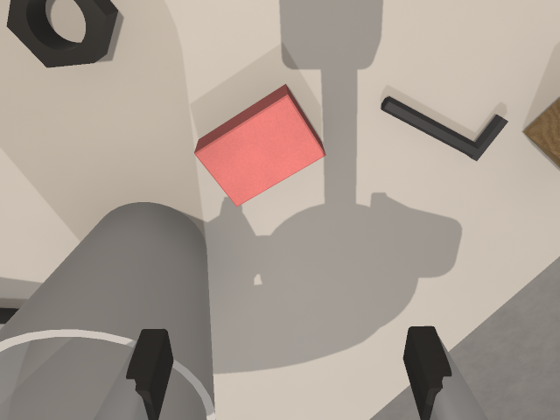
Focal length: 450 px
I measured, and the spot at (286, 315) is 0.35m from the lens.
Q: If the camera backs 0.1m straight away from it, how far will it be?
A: That comes to 0.45m.
